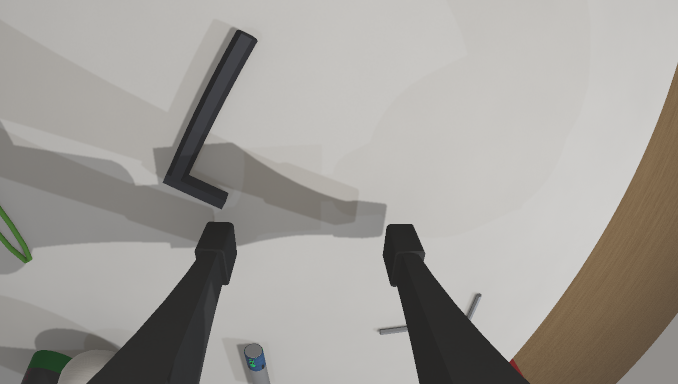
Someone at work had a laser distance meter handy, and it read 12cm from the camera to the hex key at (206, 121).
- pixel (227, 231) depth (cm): 13.7
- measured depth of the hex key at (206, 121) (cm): 12
